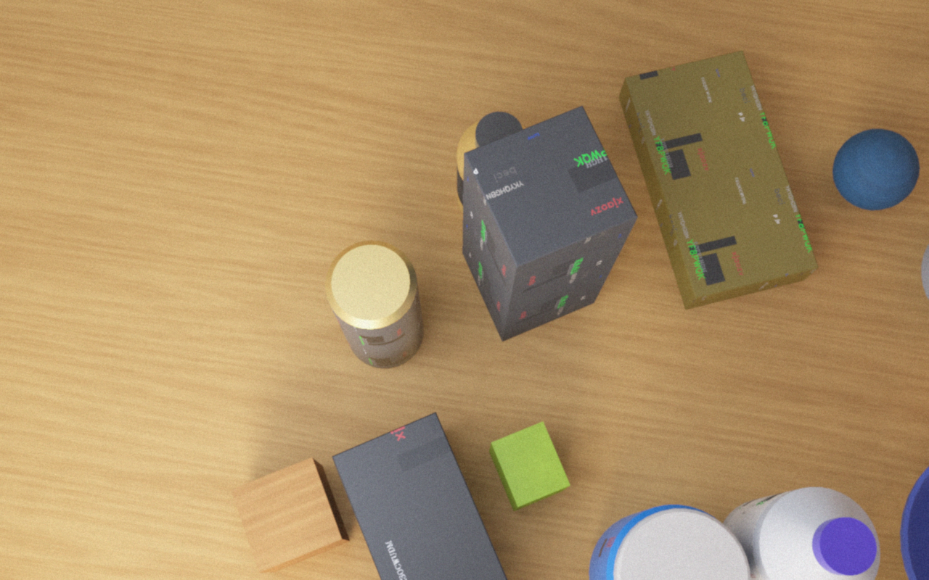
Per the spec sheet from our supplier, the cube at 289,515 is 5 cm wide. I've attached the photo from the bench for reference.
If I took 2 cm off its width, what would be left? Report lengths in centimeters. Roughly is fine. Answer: 3 cm.
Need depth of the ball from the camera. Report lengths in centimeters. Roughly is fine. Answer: ~62 cm.
